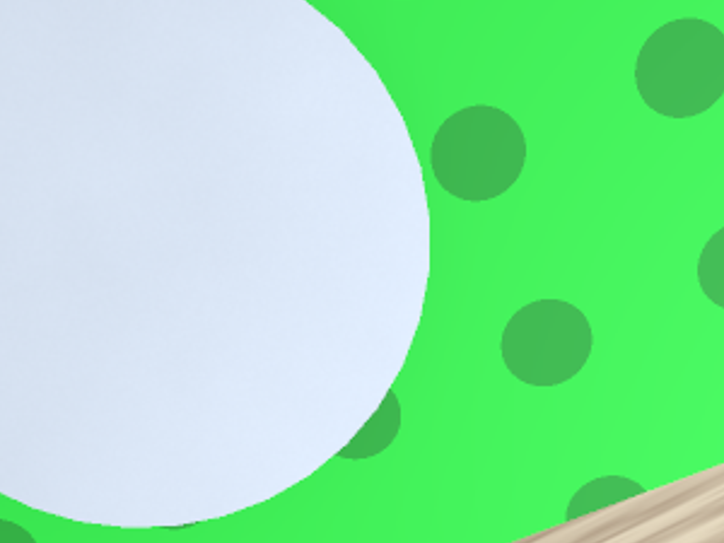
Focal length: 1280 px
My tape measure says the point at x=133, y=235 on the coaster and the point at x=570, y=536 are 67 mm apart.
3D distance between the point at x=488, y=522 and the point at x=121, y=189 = 62 mm.
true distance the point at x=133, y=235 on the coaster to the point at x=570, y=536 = 67 mm.
